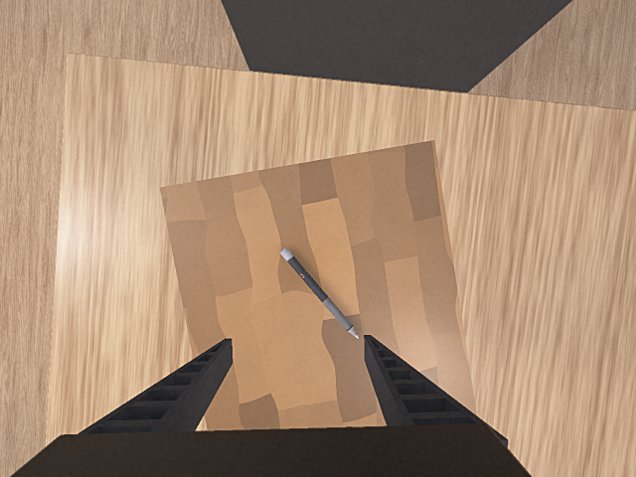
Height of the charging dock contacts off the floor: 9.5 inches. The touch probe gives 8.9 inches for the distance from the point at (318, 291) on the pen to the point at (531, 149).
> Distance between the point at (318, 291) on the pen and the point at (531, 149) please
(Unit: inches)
8.9 inches
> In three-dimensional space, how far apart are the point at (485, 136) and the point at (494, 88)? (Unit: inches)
45.5 inches
